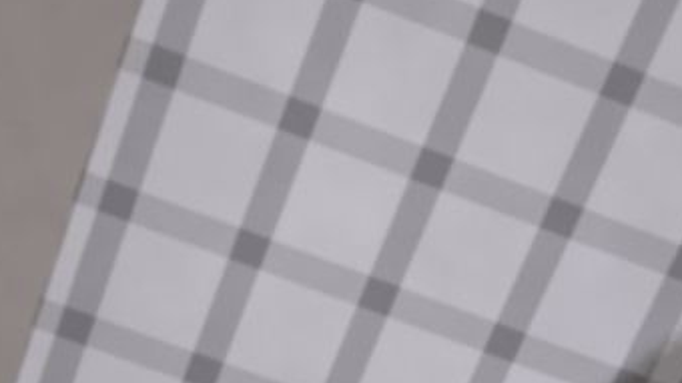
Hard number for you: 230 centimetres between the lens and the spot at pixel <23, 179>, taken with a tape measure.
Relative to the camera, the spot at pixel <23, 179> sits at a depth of 230 centimetres.
